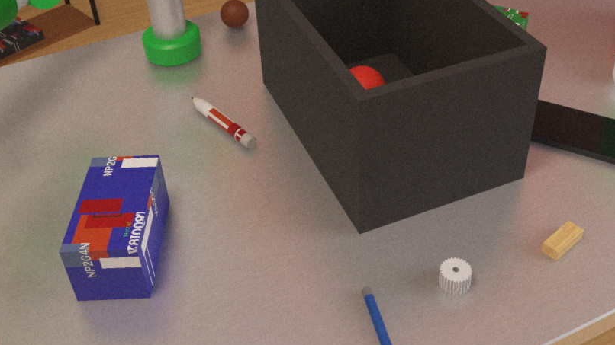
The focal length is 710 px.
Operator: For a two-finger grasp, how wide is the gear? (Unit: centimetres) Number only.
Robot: 2.8
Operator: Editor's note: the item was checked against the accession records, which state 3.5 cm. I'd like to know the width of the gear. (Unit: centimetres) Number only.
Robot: 3.5
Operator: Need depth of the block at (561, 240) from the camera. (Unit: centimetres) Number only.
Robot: 88.2
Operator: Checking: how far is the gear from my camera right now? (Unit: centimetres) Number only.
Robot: 83.6
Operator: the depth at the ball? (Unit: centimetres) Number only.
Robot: 132.3
